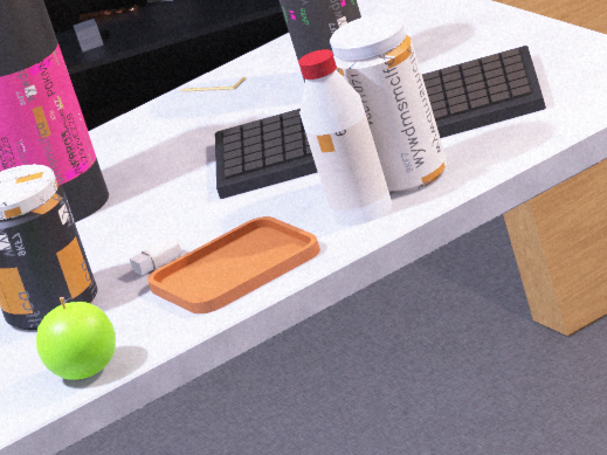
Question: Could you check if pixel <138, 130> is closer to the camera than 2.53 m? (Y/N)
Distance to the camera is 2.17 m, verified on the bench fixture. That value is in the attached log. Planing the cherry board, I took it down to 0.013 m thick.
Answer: Y.

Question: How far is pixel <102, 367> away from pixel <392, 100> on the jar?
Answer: 0.25 m.

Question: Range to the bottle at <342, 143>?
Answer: 1.9 m.

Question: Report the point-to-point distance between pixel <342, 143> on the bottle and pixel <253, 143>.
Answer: 0.17 m.

